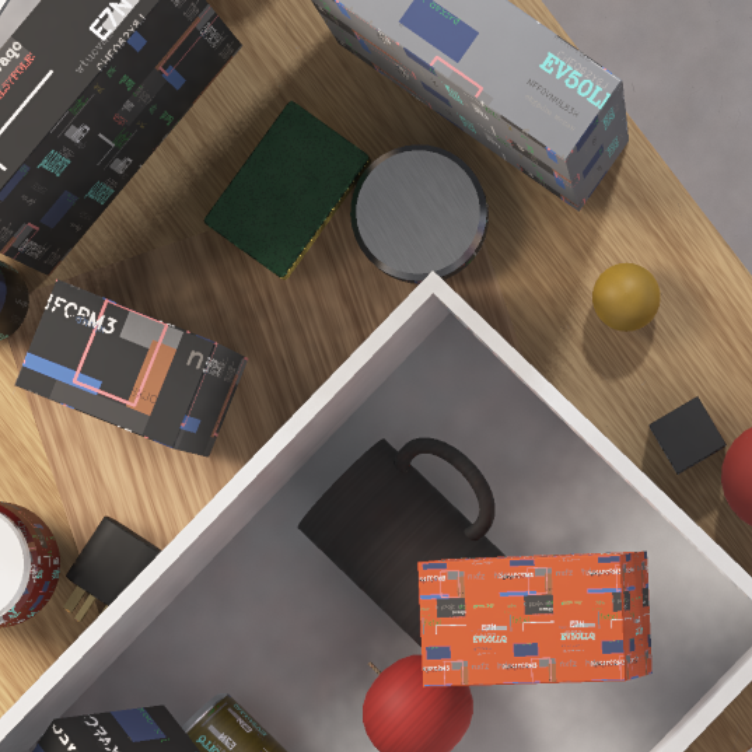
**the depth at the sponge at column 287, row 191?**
2.33 metres.

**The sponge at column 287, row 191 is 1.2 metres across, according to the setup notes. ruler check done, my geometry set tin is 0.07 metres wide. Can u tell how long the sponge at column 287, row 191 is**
0.09 metres.

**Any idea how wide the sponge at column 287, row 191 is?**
About 0.06 metres, going by the photo. Is 1.2 metres a typo?

